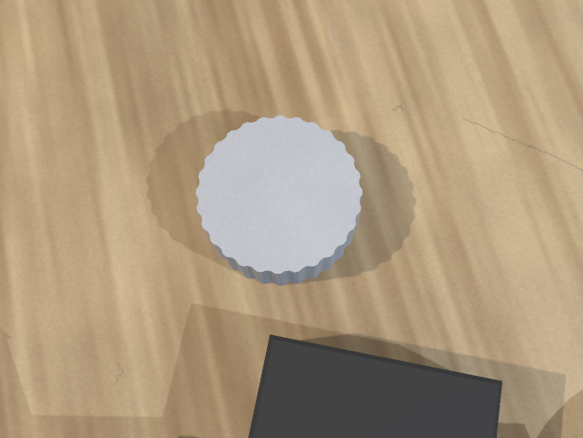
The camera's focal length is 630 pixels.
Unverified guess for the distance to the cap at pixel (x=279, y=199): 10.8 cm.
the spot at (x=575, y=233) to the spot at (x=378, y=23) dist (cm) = 7.7
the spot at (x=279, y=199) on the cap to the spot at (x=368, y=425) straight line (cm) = 5.4
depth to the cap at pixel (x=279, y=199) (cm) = 14.8
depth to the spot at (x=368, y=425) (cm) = 12.7
